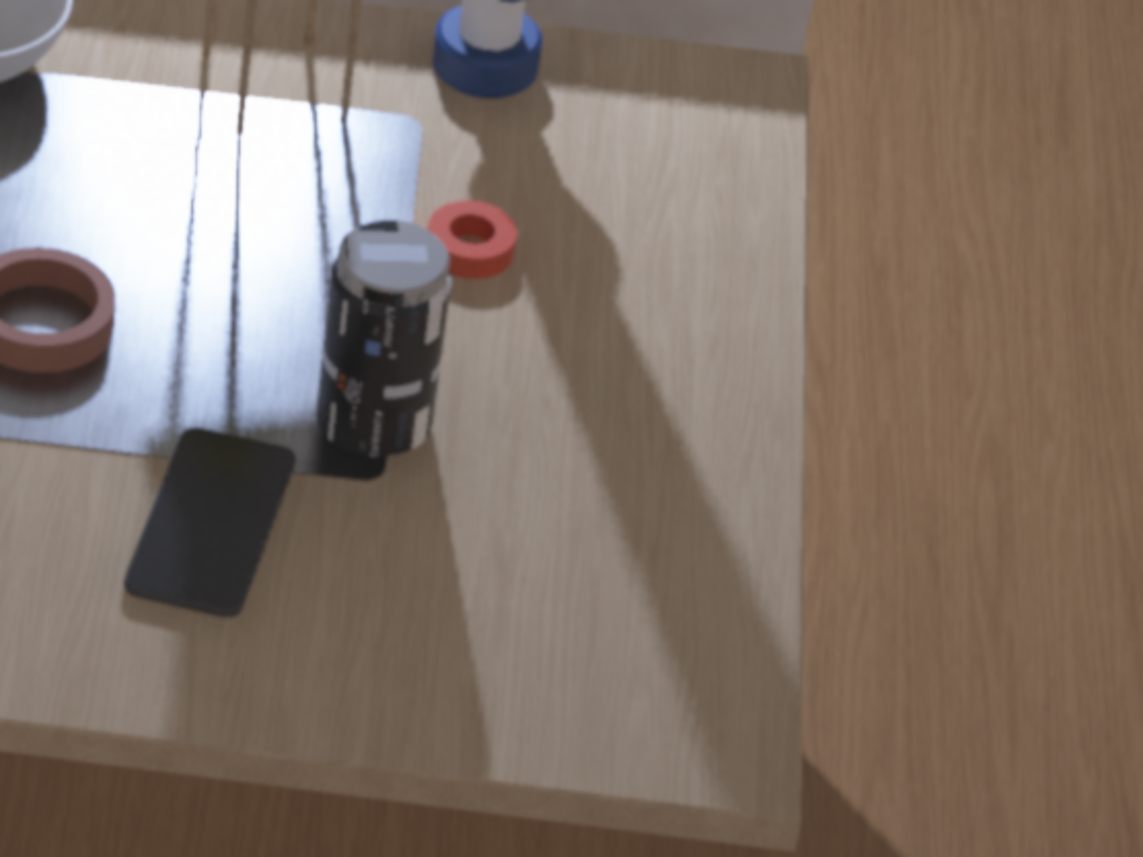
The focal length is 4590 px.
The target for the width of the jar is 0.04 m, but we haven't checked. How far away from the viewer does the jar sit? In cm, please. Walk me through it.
Physical span: about 7.6 cm
Edges: (325, 330), (444, 345)
Span in pixels = sqrt((444 - 325)^2 + (345 - 330)^2) = 120 px
Distance = focal length * physical span / span in pixels = 4590 * 7.6 / 120 = 290.7 cm
